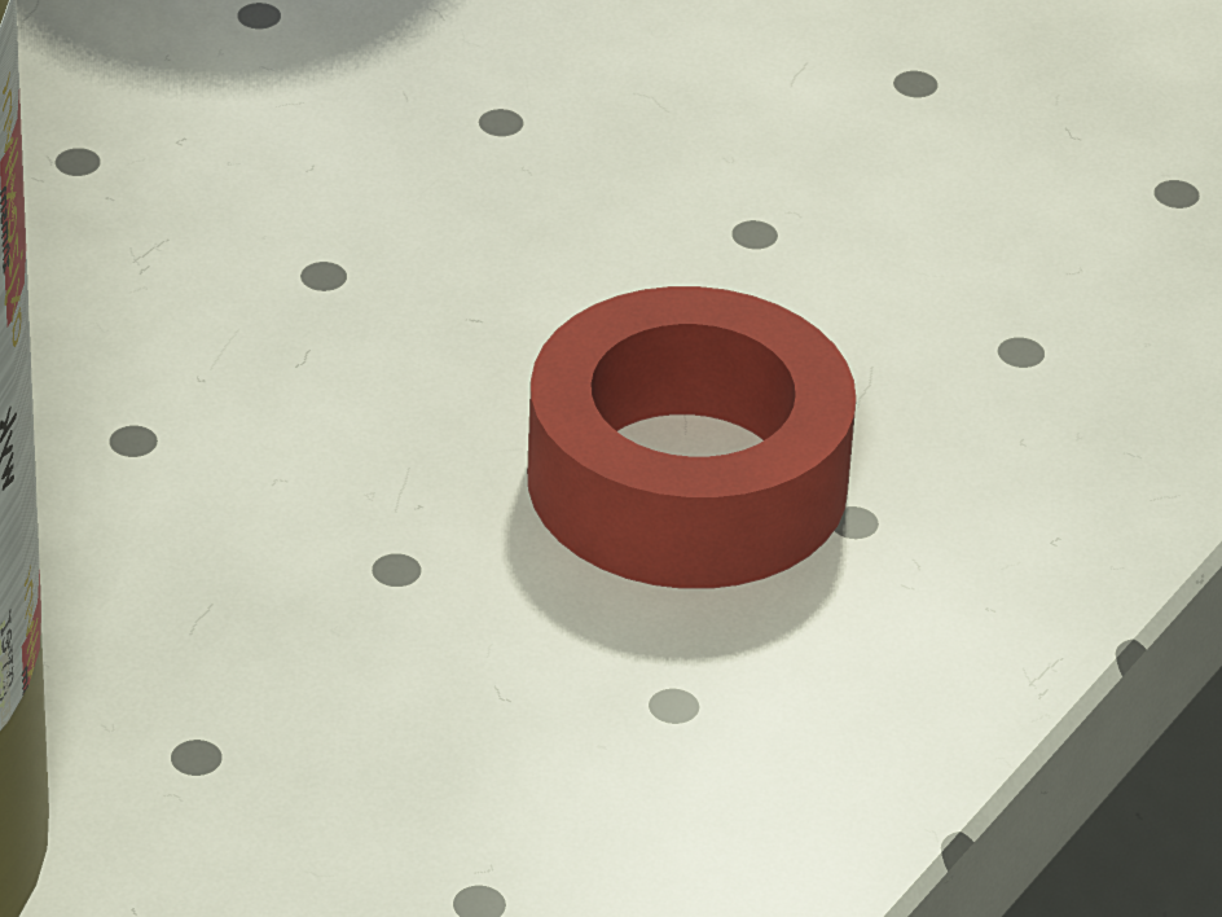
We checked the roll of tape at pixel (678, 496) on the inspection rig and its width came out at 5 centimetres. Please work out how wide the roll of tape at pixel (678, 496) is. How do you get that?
True span: about 5.0 cm (your figure)
Answer: 5.0 cm
